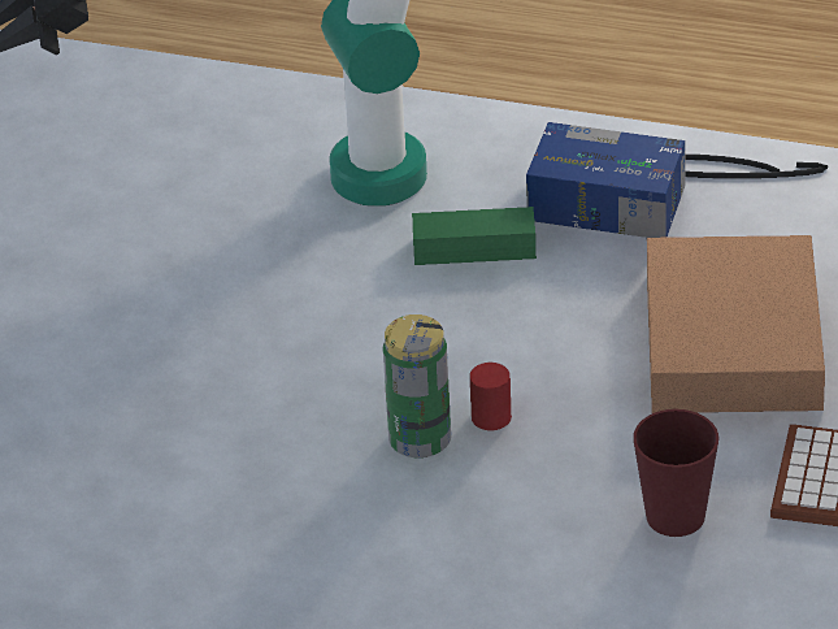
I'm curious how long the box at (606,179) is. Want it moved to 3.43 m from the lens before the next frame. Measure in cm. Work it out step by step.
Depth ≈ 364.0 cm
Edges: (528, 170), (683, 191)
Apparent size = √((683 - 528)² + (191 - 170)²) = 156 px
Focal length ≈ 3290 px
Real size = depth × apparent size / focal length = 364.0 × 156 / 3290 = 17.3 cm
